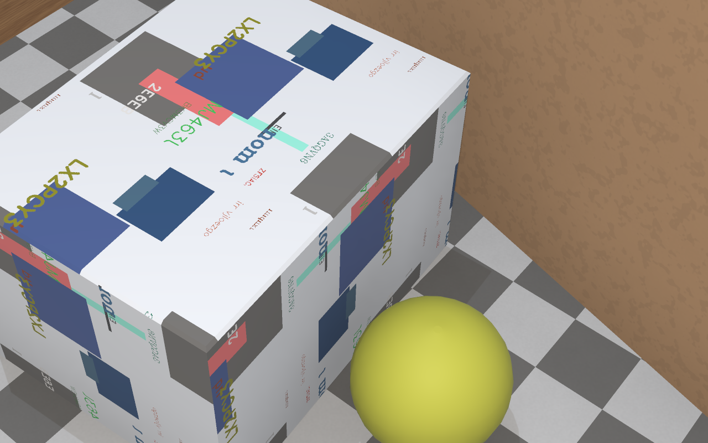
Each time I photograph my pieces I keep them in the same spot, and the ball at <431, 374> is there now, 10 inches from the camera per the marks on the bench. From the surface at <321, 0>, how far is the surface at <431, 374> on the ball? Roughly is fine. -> 6 inches.
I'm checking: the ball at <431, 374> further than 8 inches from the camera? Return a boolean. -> True
